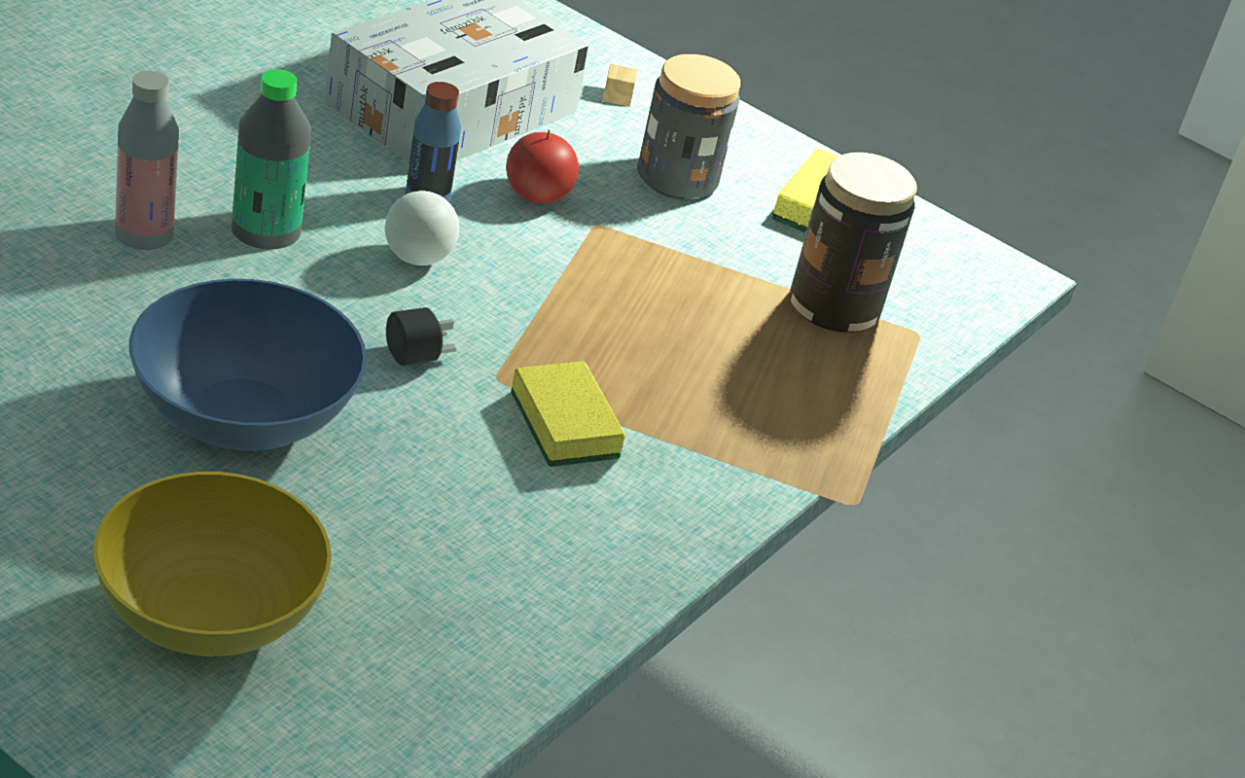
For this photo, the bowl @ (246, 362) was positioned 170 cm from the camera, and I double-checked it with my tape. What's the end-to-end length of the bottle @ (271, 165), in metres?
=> ~0.16 m.
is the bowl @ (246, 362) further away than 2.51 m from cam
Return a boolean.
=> False
